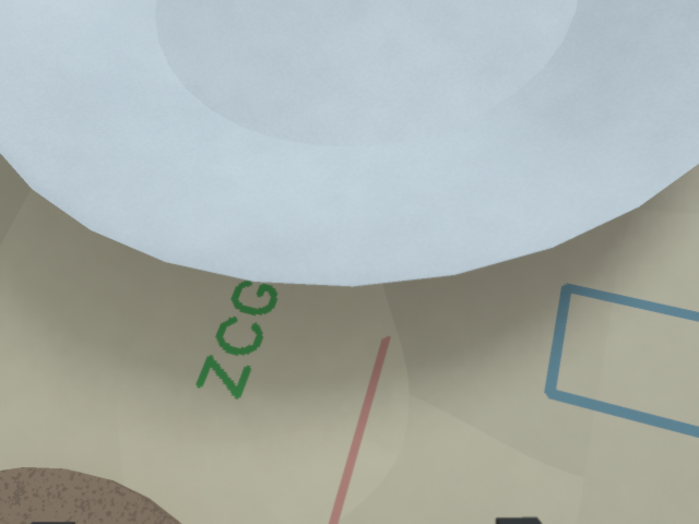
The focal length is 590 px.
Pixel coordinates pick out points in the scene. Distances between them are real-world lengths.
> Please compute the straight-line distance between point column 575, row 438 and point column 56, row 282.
12.6 cm
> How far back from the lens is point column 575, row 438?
11.9 cm
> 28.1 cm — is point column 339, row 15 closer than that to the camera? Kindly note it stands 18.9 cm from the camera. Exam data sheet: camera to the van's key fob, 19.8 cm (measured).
yes
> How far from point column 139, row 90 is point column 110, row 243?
4.8 cm
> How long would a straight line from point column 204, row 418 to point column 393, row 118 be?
9.6 cm
